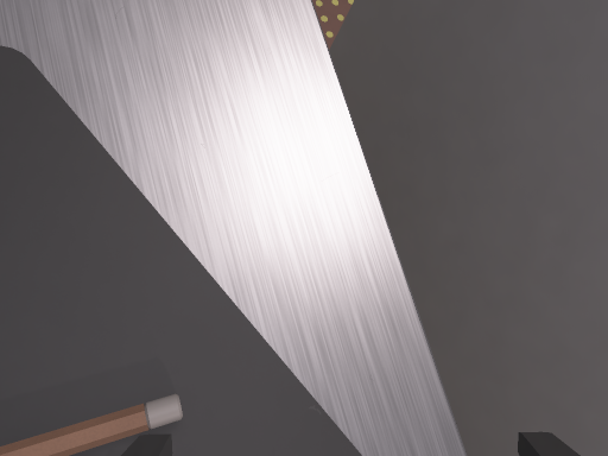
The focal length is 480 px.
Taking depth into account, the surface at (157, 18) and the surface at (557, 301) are 0.46 m apart.
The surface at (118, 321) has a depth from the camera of 0.19 m.
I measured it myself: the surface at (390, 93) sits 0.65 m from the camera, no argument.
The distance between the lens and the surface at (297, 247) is 0.21 m.
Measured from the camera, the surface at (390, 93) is 0.65 m away.
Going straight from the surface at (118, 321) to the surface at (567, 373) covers 0.45 m.
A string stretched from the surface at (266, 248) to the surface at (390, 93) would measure 0.5 m.
